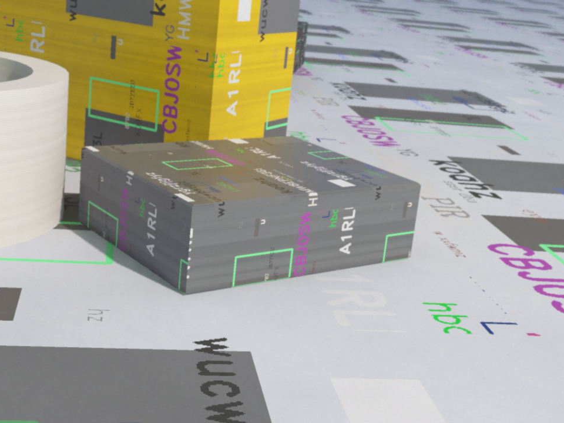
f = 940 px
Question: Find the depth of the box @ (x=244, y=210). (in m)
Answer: 0.264 metres

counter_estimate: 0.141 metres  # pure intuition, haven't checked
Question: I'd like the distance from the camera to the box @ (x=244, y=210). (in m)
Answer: 0.264 metres

